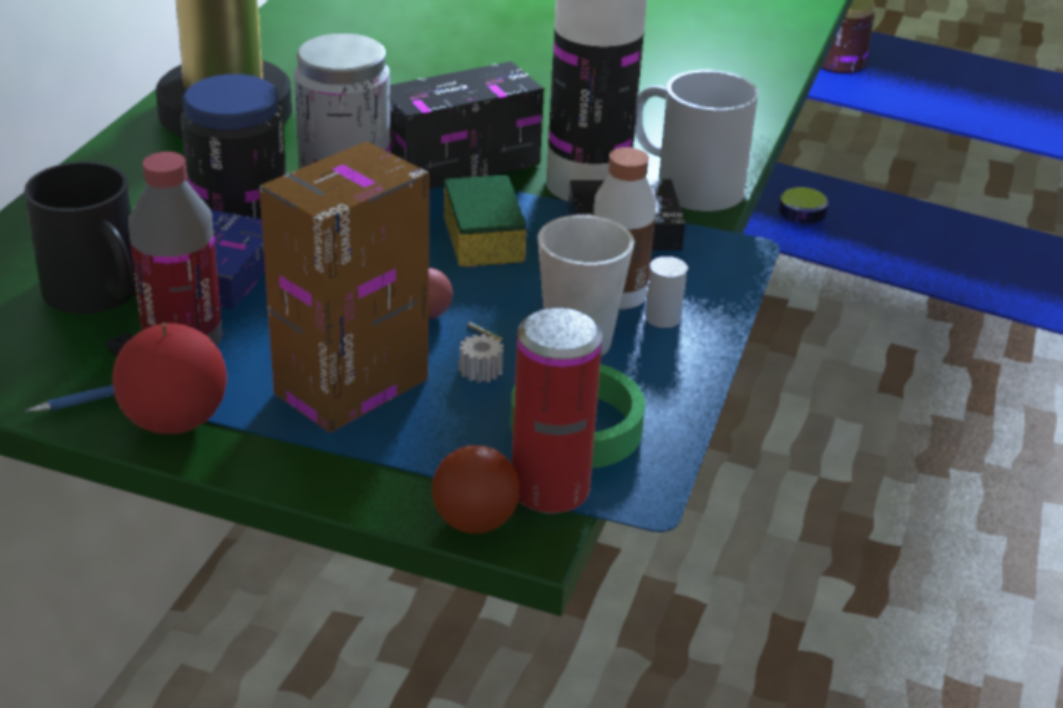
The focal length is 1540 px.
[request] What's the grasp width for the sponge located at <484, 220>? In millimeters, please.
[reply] 63 mm.
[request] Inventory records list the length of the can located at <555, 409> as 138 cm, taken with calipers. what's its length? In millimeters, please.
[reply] 138 cm can't be right. It looks like about 138 mm.
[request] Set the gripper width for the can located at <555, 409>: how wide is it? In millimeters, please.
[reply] 51 mm.
